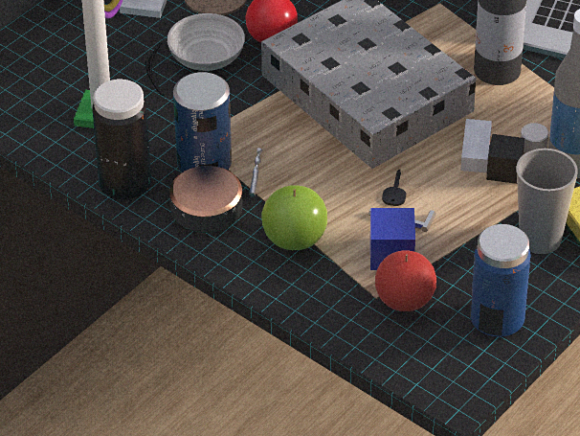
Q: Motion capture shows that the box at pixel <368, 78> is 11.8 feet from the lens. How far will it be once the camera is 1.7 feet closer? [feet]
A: 10.1 feet
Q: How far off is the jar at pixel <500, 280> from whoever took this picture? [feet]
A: 10.5 feet
